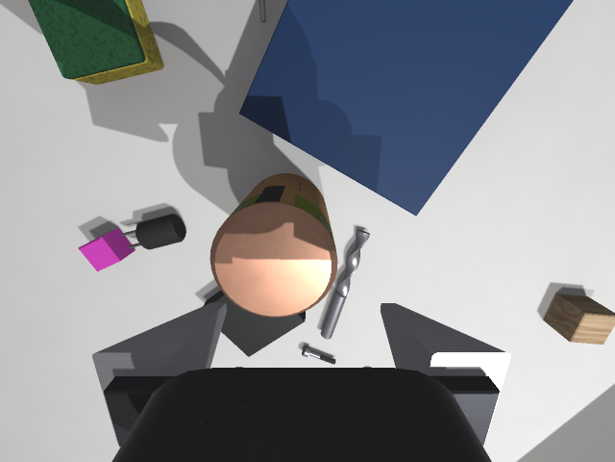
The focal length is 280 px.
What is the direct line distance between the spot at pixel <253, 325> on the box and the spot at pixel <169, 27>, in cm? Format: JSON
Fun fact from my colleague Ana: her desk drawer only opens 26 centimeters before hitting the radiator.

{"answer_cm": 26.4}

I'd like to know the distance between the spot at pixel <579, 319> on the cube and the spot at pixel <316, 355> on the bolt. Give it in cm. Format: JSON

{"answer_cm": 26}

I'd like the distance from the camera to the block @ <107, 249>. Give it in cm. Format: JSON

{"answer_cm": 24.4}

